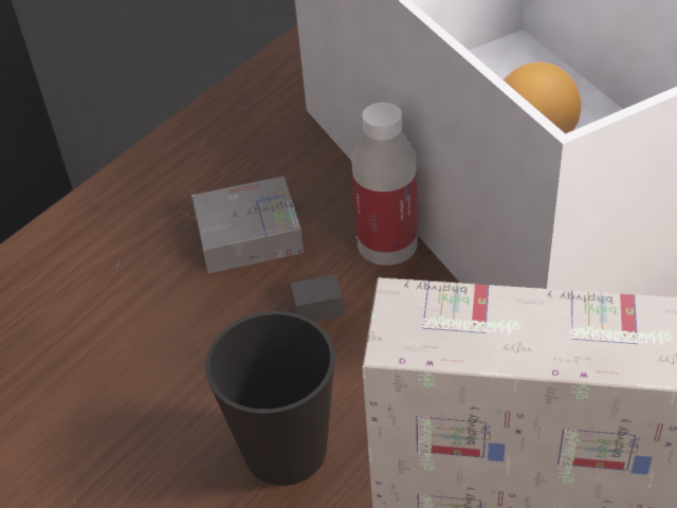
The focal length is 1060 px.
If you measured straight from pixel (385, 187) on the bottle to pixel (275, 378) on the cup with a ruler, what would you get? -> 17.7 cm
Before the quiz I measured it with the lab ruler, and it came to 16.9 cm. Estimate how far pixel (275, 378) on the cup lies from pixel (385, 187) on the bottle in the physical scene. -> 16.9 cm
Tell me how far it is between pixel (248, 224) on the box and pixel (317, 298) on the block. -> 9.7 cm
